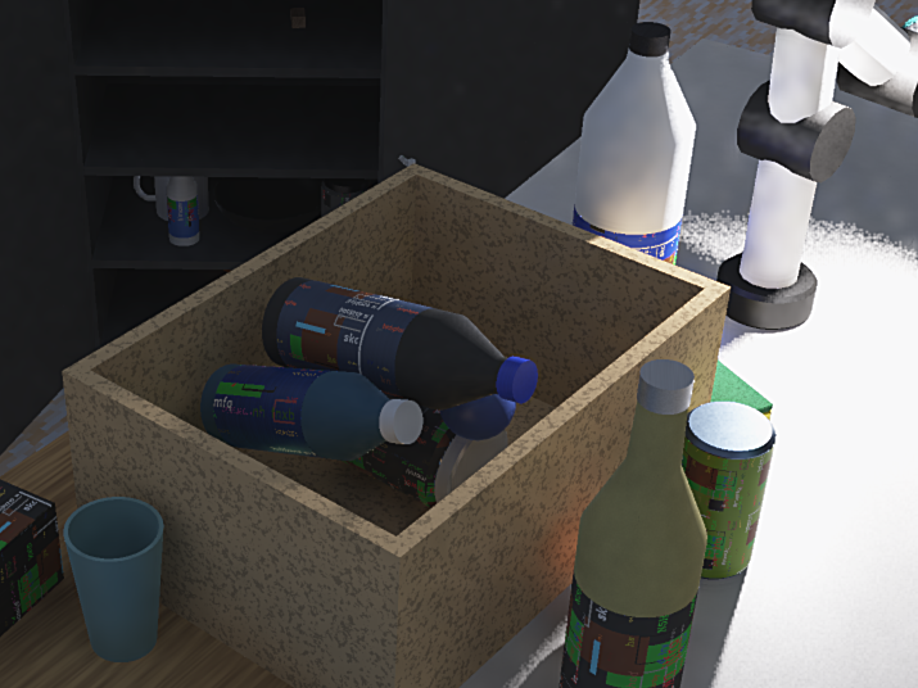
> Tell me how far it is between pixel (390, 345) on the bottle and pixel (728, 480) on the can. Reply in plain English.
Looks like 25.9 cm.
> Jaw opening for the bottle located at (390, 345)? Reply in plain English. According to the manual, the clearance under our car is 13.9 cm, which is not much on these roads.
Looks like 6.8 cm.
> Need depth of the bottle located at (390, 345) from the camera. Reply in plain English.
I'd say 116.2 cm.
